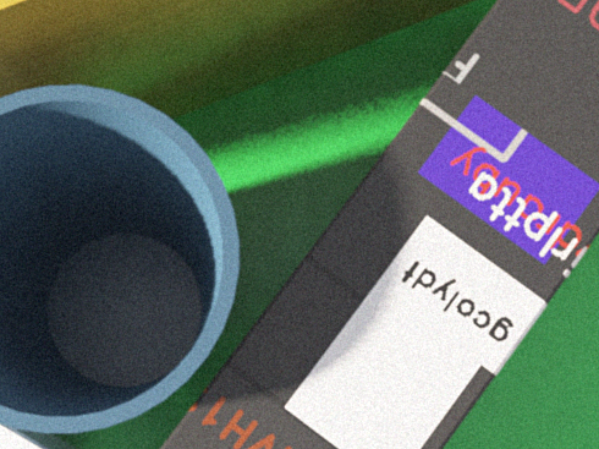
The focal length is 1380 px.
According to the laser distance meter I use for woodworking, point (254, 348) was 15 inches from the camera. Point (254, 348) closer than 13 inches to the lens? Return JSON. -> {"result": false}
